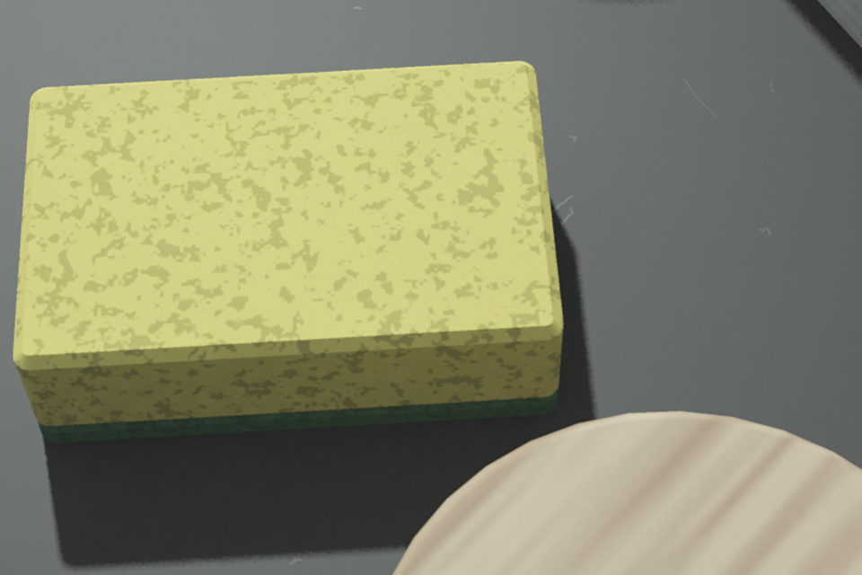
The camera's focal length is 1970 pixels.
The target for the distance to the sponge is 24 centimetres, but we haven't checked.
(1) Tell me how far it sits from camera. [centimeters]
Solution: 38 centimetres
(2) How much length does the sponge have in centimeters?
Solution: 10.3 centimetres
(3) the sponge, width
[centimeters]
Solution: 7.2 centimetres
